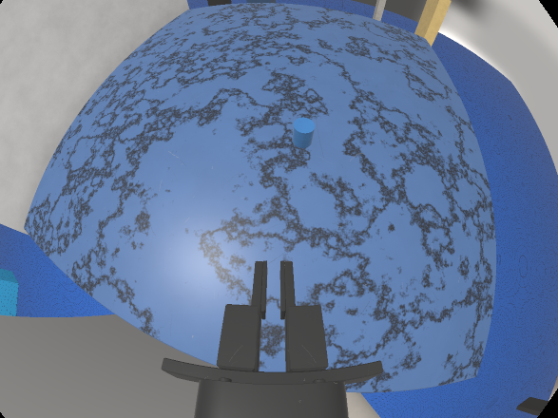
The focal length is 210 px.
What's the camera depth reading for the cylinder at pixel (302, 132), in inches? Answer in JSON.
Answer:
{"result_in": 8.7}
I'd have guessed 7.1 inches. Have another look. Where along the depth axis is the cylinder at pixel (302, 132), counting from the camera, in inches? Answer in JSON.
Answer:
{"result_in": 8.7}
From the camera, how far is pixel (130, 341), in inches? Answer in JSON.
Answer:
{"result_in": 17.6}
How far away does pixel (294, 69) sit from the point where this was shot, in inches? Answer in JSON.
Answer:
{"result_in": 12}
